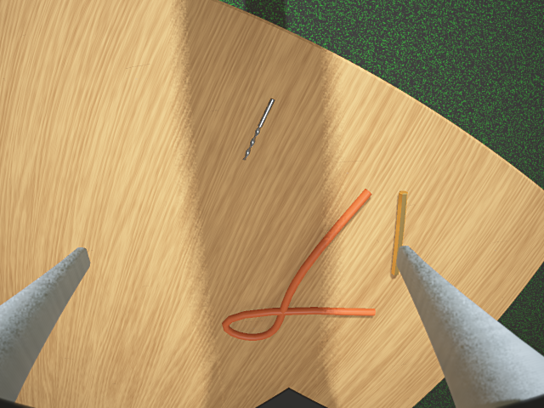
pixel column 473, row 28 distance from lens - 92 cm
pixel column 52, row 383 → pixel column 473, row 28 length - 130 cm
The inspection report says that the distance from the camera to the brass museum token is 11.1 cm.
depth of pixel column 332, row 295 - 31.9 cm
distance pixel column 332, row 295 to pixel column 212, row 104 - 19.1 cm
